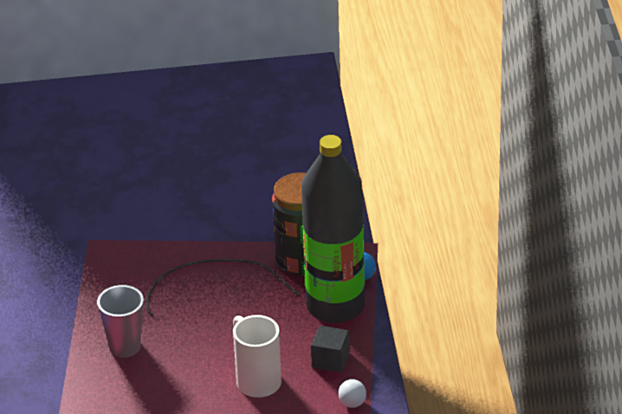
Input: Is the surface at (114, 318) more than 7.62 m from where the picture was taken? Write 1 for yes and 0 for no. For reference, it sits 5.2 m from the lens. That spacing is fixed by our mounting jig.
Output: 0.
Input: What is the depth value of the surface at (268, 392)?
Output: 5.19 m.
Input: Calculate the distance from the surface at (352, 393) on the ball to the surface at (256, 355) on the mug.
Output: 0.19 m.
